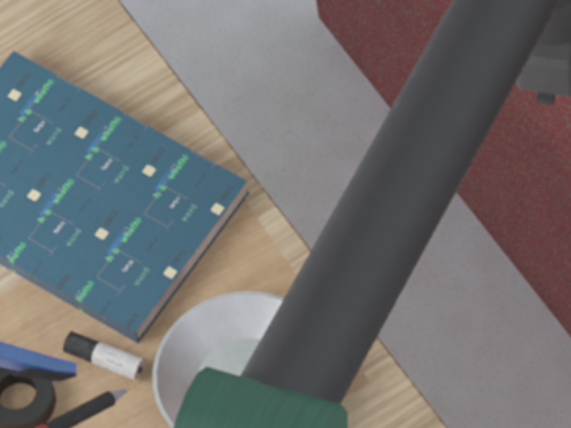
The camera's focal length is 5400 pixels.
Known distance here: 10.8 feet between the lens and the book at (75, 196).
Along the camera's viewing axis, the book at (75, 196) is 10.8 feet out.
